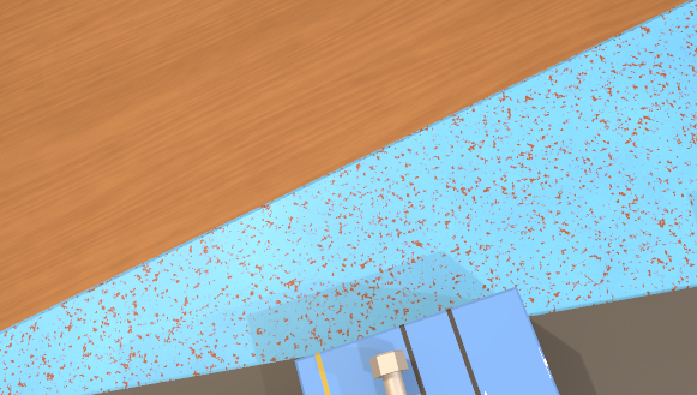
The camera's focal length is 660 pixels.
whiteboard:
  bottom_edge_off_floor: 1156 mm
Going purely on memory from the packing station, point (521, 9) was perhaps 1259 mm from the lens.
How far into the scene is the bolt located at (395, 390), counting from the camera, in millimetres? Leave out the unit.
196

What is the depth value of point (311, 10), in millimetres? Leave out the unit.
1244

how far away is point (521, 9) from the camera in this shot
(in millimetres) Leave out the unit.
1183

